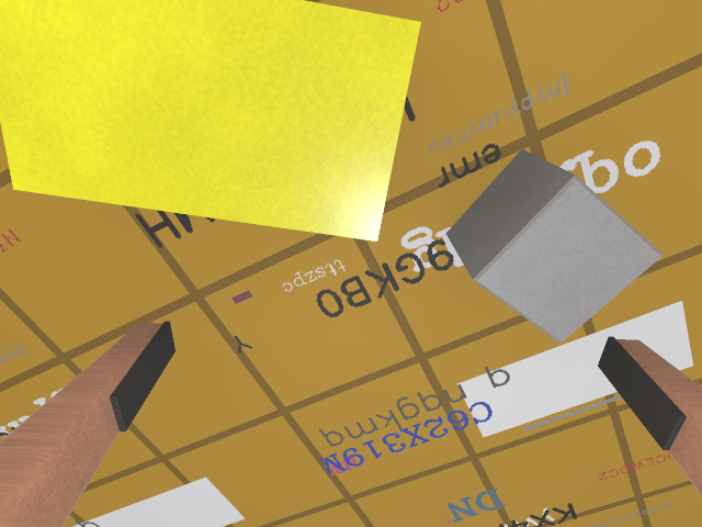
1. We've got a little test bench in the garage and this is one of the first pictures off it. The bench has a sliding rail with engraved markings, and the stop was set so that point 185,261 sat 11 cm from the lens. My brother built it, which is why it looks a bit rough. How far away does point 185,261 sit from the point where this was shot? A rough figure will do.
11 cm
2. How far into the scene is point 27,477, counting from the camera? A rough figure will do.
6 cm
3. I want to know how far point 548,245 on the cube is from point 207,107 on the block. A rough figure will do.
7 cm
